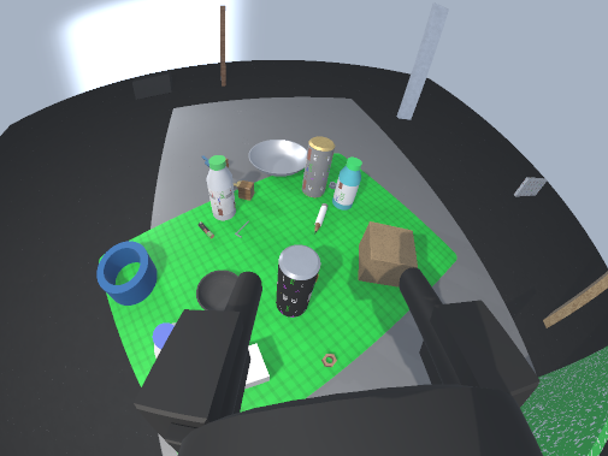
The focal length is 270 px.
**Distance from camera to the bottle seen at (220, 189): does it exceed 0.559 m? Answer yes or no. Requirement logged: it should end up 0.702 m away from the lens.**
no

